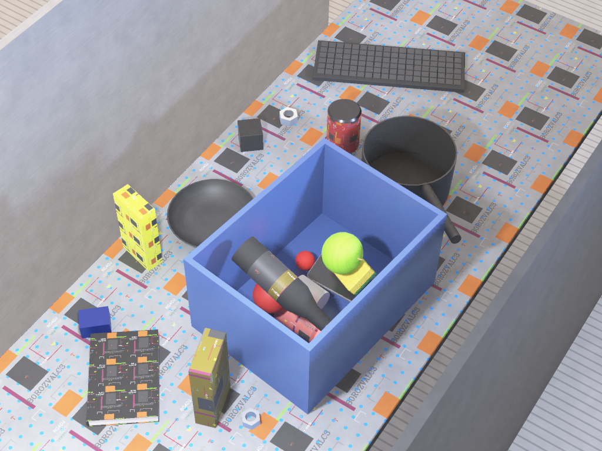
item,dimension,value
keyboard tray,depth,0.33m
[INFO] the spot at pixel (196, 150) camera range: 2.9m
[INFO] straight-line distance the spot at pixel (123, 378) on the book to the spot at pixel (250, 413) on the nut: 0.25m
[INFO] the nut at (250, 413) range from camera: 2m
